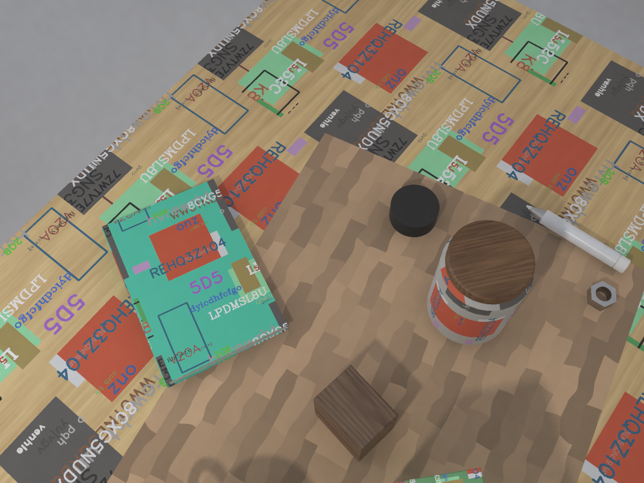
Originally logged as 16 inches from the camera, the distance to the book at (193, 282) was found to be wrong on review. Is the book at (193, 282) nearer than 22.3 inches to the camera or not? no
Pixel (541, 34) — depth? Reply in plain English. The z-distance from the camera to pixel (541, 34) is 35.2 inches.
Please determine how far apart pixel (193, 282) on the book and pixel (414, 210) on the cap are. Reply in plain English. Straight-line distance, pixel (193, 282) on the book to pixel (414, 210) on the cap: 10 inches.
